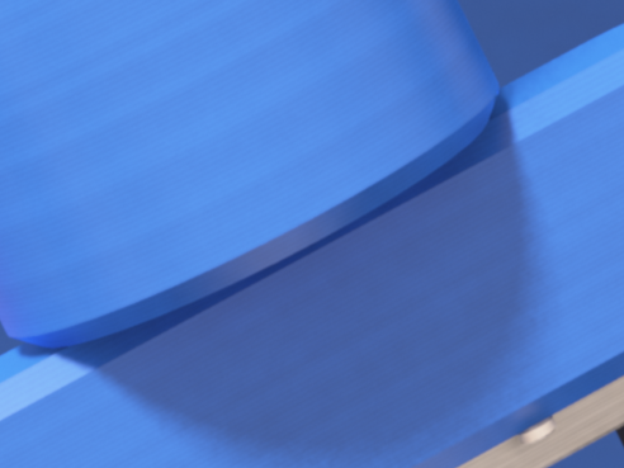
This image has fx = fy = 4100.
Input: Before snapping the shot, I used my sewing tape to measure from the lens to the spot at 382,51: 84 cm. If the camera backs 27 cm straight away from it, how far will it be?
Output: 111 cm.
